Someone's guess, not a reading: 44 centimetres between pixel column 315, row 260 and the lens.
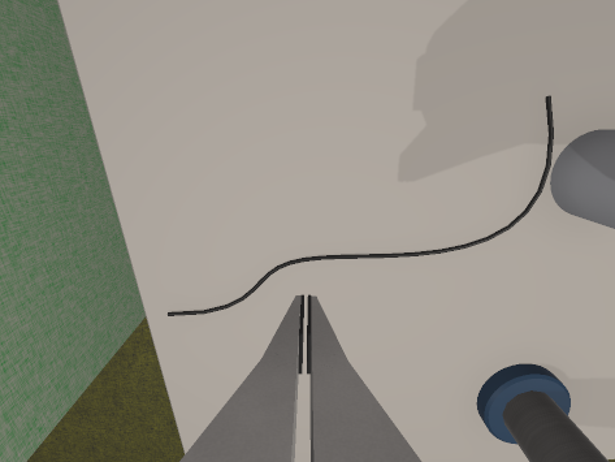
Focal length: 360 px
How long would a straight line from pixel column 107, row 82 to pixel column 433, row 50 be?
26.6 centimetres.

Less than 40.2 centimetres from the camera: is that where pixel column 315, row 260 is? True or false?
True.

